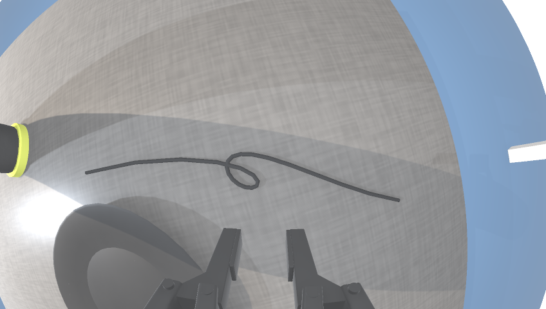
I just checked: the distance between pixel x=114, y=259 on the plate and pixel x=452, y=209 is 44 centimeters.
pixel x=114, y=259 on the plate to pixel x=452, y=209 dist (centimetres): 44
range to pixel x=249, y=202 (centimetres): 21
